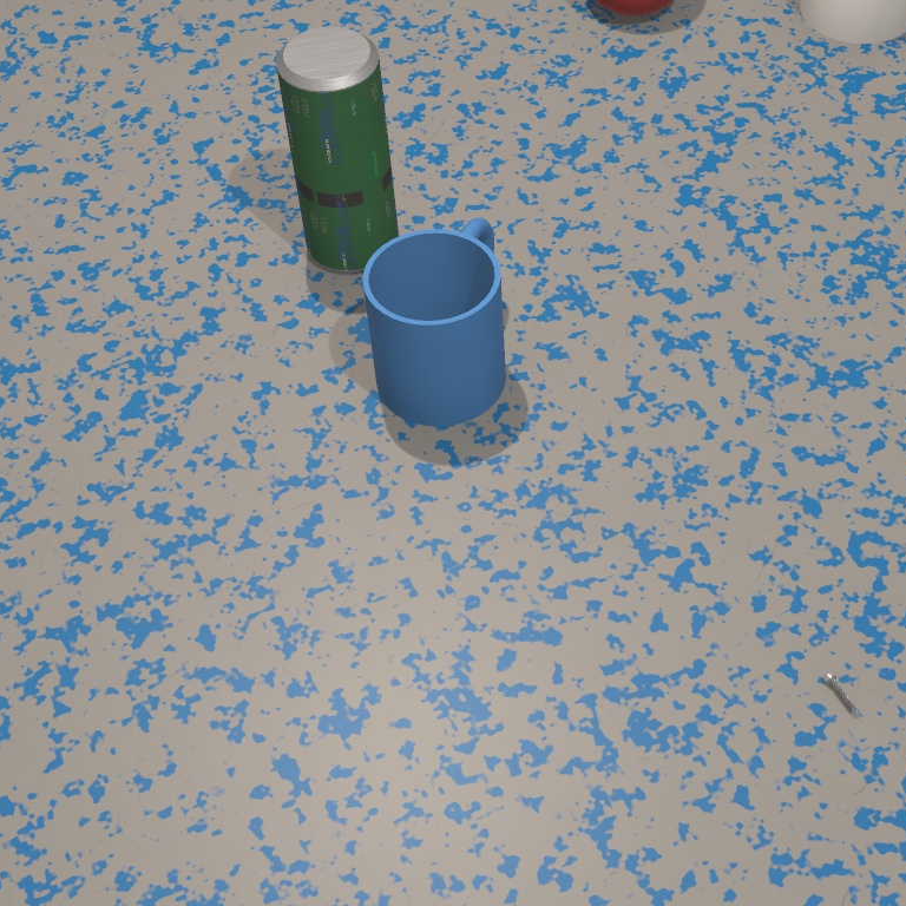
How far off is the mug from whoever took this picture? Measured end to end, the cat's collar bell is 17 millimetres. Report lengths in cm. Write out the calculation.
Physical size ~ 10.1 cm
Opposite edges: (425, 230), (451, 424)
Size in the image = sqrt((451 - 425)**2 + (424 - 230)**2) = 196 px
Focal length ~ 1700 px
Depth = focal length * physical size / size in the image = 1700 * 10.1 / 196 = 87.6 cm
